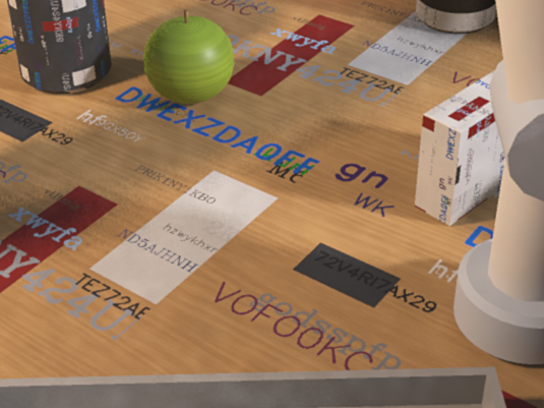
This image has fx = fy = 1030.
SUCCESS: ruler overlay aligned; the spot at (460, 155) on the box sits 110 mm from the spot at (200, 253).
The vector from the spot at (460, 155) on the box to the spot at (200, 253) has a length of 110 mm.
